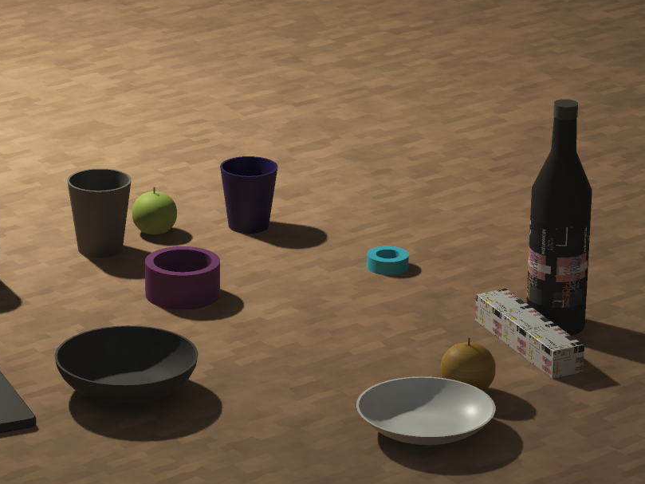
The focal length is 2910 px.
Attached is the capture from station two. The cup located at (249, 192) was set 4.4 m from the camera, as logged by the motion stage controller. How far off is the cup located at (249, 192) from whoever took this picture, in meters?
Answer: 4.4 m
